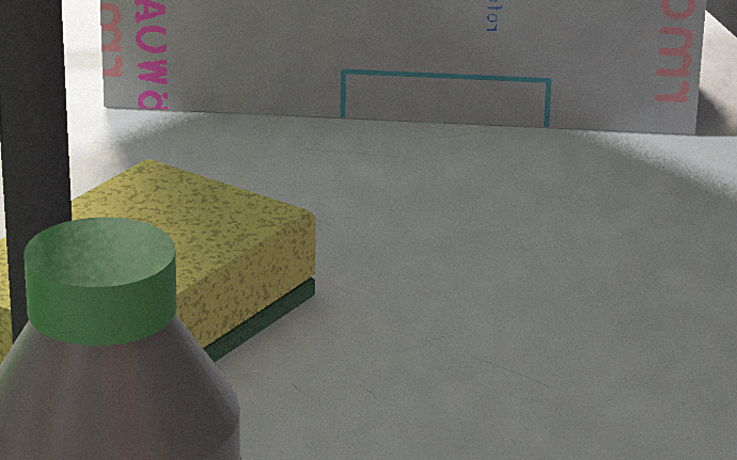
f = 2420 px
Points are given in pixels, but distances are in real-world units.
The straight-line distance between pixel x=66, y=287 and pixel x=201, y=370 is 37 mm.
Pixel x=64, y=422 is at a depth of 471 mm.
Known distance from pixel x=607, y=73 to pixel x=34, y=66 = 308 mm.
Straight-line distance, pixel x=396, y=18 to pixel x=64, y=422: 361 mm.
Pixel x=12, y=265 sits 573 mm from the camera.
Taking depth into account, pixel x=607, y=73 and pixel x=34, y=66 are 308 mm apart.
